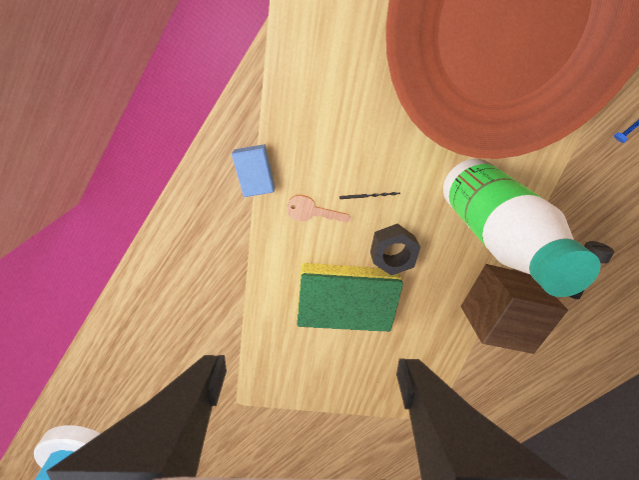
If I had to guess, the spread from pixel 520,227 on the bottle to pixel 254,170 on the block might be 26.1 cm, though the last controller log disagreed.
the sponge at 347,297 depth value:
33.5 cm
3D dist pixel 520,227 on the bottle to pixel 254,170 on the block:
19.2 cm
